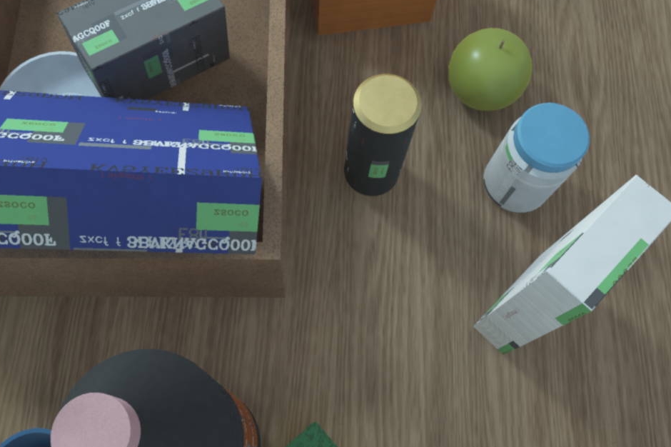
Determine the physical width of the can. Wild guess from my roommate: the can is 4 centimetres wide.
About 5 centimetres across.
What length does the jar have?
around 11 centimetres
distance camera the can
Approximately 49 centimetres.
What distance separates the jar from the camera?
About 51 centimetres from the camera.
